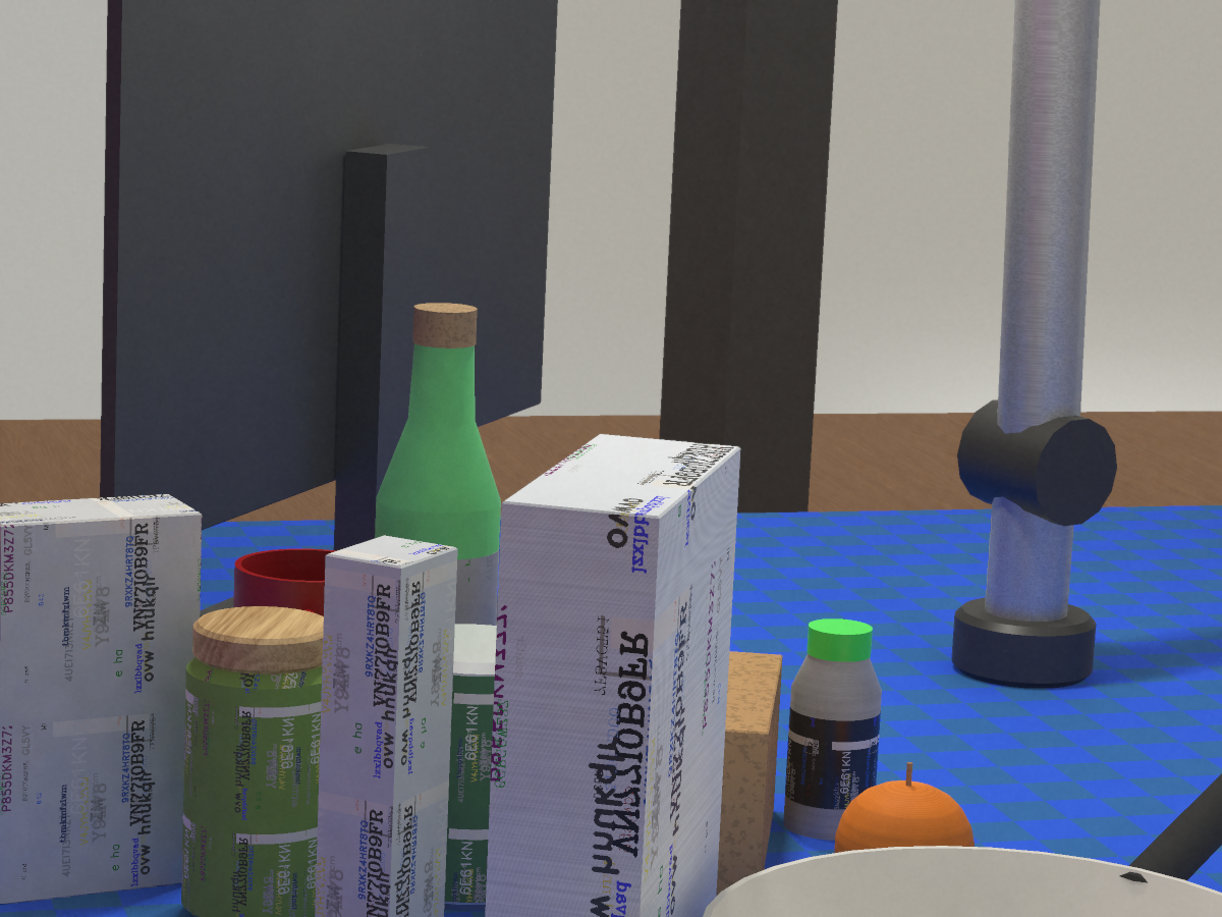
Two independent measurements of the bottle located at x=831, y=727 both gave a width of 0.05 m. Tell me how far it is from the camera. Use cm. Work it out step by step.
Real size ~ 5.0 cm (your figure)
Edge pixels: (789, 726), (879, 732)
Size in pixels = sqrt((879 - 789)**2 + (732 - 726)**2) = 90 px
Focal length ~ 3210 px
Depth = focal length * real size / size in pixels = 3210 * 5.0 / 90 = 178.3 cm
